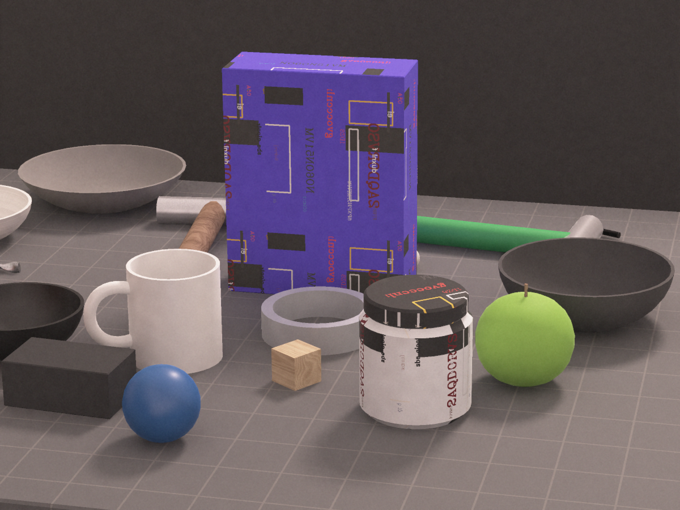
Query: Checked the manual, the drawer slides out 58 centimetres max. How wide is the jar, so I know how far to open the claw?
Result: The true width of the jar is 8 centimetres.
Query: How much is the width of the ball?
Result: In reality, the ball is 6 centimetres wide.
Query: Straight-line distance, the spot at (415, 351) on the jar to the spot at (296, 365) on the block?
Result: Straight-line distance, the spot at (415, 351) on the jar to the spot at (296, 365) on the block: 13 centimetres.
